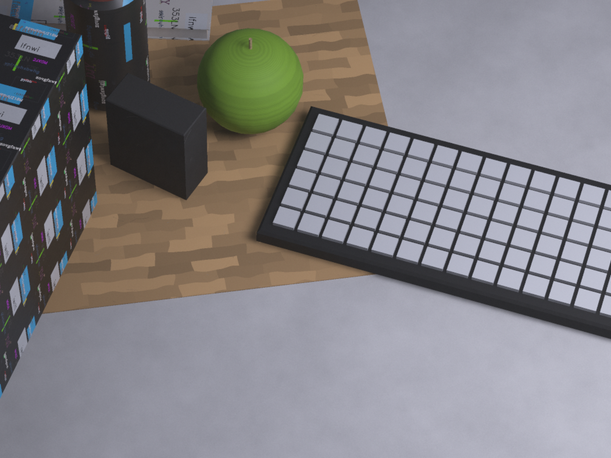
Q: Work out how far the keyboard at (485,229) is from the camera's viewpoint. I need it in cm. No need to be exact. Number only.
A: 151
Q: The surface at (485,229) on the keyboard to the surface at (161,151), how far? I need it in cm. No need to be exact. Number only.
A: 25
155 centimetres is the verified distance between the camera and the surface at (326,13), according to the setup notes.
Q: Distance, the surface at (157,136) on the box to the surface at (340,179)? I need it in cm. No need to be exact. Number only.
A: 13
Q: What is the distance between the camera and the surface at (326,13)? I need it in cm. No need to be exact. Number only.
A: 155
